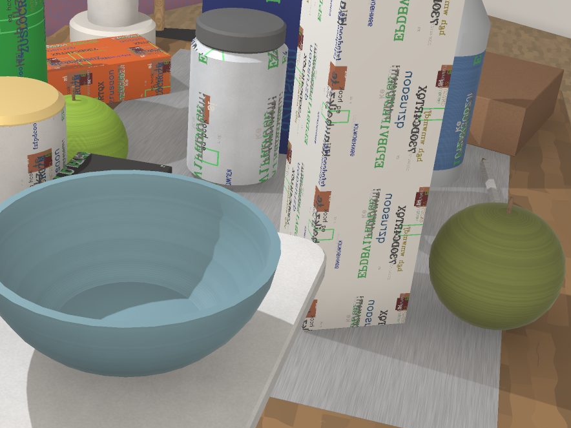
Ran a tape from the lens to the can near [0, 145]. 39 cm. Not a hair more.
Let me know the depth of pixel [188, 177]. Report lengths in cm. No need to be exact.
23 cm
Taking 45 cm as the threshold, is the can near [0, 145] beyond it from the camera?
no
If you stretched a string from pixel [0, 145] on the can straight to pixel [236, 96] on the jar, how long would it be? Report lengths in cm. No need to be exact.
14 cm
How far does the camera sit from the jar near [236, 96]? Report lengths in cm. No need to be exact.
49 cm
